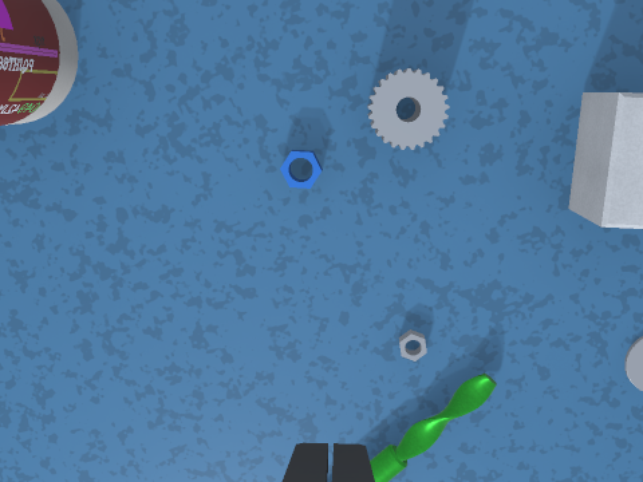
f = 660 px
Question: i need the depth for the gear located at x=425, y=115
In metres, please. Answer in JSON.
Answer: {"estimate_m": 0.213}

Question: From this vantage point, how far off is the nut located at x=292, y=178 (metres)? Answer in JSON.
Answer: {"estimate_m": 0.236}

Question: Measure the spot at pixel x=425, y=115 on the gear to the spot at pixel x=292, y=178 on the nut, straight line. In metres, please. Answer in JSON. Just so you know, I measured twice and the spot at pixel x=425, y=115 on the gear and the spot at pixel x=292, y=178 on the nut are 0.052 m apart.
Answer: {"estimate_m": 0.052}

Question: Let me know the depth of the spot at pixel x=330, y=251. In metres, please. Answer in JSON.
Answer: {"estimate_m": 0.246}

